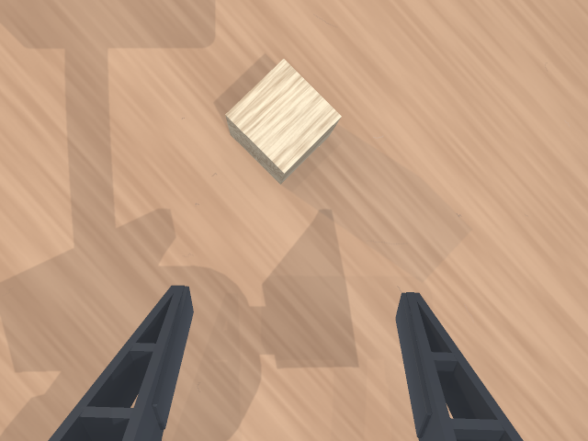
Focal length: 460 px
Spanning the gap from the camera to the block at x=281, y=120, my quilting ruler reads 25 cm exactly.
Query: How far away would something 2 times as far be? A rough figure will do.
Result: That comes to 50 cm.
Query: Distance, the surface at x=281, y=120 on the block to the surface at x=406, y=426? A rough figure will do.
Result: It comes to 20 cm.
